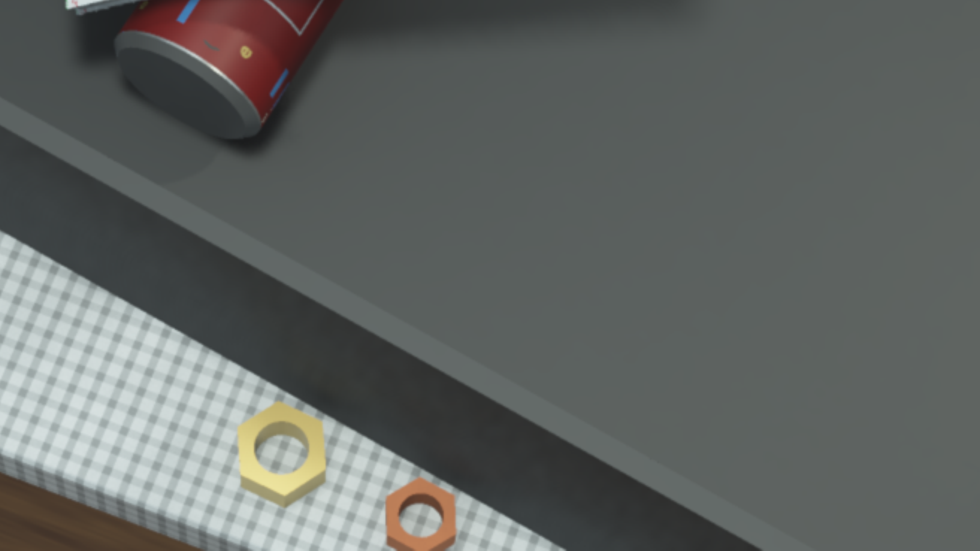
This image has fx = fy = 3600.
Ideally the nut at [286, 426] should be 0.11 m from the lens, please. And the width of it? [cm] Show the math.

Distance from the camera ≈ 134.5 cm
Edge pixels: (239, 456), (324, 451)
Apparent span = sqrt((324 - 239)^2 + (456 - 451)^2) = 85 px
Real span = distance from the camera * apparent span / focal length = 134.5 * 85 / 3600 = 3.2 cm
